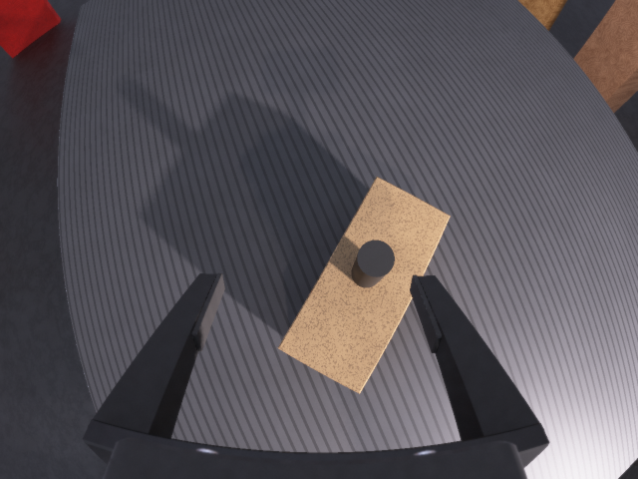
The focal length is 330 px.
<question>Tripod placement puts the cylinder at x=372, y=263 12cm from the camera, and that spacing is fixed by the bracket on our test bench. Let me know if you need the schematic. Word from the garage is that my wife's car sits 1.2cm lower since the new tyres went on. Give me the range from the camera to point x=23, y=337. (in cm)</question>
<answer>About 72.3cm</answer>
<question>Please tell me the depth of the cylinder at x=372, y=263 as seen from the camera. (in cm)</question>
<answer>12cm</answer>
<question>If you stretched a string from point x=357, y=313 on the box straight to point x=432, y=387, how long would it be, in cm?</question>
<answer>About 9.2cm</answer>
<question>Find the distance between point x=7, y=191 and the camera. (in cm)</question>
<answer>About 87.2cm</answer>
